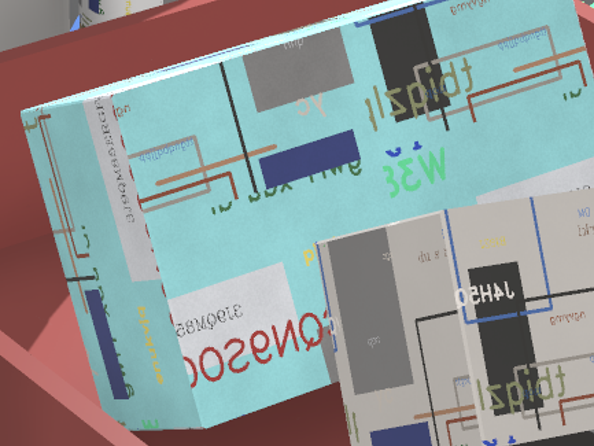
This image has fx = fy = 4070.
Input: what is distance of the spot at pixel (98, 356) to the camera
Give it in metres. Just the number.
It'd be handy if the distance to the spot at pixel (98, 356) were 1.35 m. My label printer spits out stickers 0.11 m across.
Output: 1.32
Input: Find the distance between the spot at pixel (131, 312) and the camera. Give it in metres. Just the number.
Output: 1.29
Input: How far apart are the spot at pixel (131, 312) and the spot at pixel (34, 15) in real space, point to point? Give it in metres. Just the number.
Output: 0.2
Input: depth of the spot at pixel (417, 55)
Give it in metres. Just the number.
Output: 1.32
